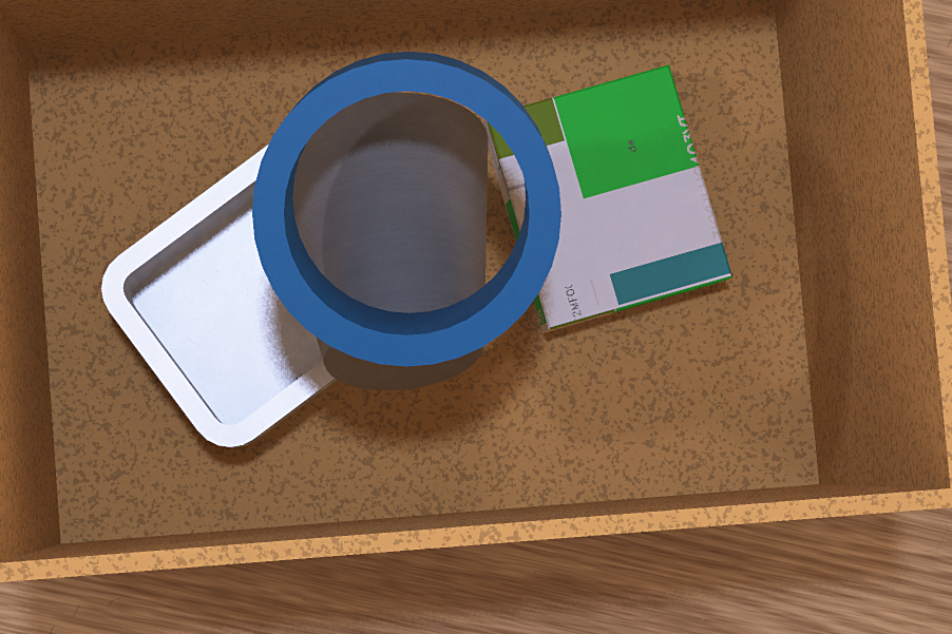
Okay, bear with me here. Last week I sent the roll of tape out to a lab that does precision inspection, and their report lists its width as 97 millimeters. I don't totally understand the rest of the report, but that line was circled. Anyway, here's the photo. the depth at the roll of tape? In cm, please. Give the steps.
Real size ~ 9.7 cm (from the question)
Edges: (297, 320), (518, 100)
Apparent size = sqrt((518 - 297)**2 + (320 - 100)**2) = 312 px
Focal length ~ 2780 px
Distance from the camera = focal length * real size / apparent size = 2780 * 9.7 / 312 = 86.4 cm
